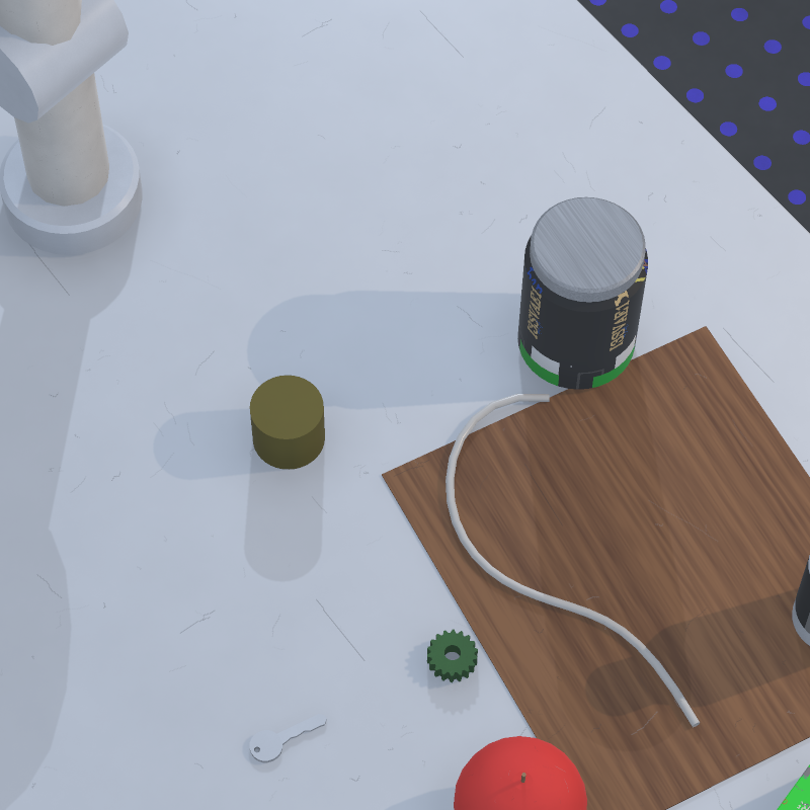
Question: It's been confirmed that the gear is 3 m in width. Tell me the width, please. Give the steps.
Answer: 3 m can't be right, so I'll go by the picture.
Distance ≈ 163.9 cm
Edge pixels: (427, 656), (477, 656)
Size in pixels = 477 - 427 = 50 px
Focal length ≈ 2540 px
Physical size = distance * size in pixels / focal length = 163.9 * 50 / 2540 = 3.2 cm
